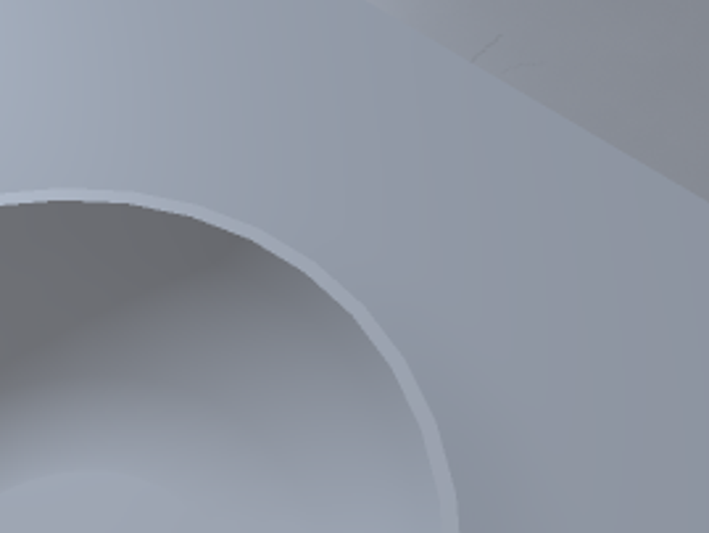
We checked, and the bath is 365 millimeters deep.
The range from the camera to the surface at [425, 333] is 240 millimeters.
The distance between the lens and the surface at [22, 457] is 235 millimeters.
